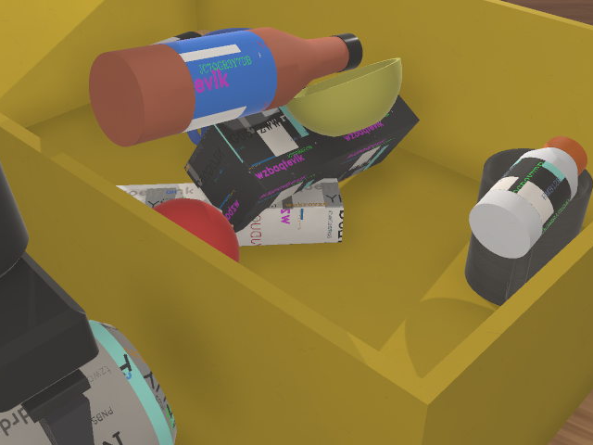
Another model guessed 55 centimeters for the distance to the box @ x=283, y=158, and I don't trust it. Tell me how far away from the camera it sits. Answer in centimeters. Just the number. 59
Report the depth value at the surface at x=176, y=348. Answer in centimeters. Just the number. 40
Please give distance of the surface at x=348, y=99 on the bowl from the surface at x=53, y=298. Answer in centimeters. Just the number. 33
